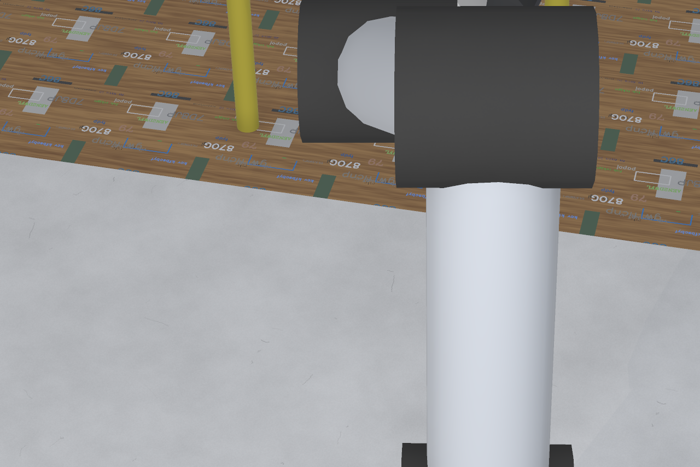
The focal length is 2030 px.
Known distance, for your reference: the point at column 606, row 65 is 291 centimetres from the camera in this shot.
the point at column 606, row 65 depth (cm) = 291
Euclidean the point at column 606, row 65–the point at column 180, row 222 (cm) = 159
